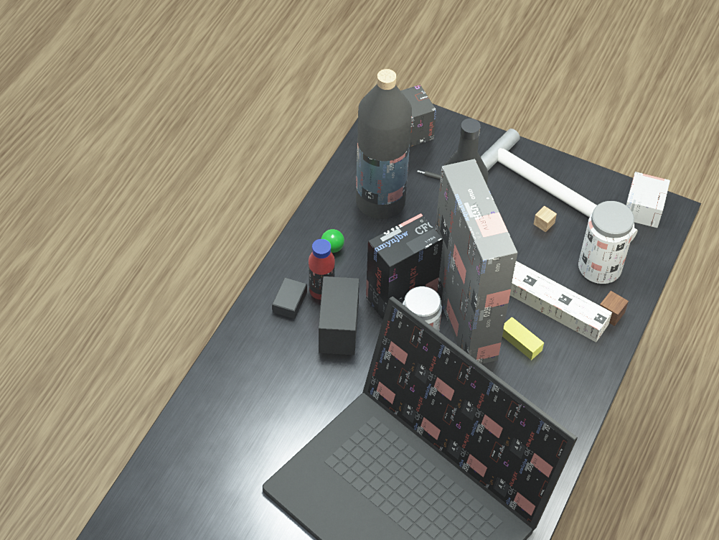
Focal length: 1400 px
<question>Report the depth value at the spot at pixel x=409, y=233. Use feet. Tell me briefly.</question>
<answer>About 7.3 ft.</answer>
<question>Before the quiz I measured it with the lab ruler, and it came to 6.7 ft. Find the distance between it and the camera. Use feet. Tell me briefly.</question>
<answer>From what you told me, 6.7 ft.</answer>
